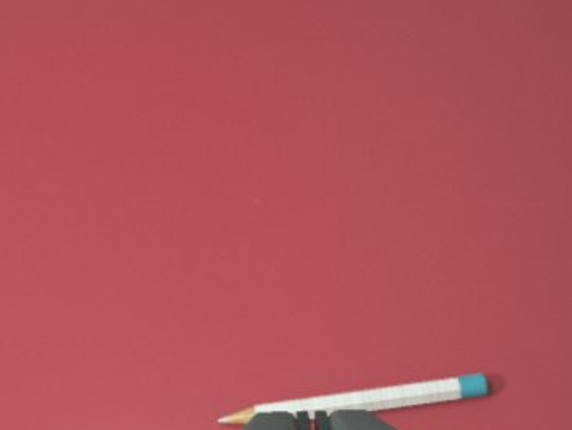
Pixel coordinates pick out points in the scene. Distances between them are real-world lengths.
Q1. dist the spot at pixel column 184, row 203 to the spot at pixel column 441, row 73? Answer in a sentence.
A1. The 3D distance between the spot at pixel column 184, row 203 and the spot at pixel column 441, row 73 comes to 183 mm.

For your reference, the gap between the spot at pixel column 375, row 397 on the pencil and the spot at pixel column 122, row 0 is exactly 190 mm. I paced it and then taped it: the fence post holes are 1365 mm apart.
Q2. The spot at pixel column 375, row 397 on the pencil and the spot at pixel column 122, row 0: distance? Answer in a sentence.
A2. Taking depth into account, the spot at pixel column 375, row 397 on the pencil and the spot at pixel column 122, row 0 are 190 mm apart.

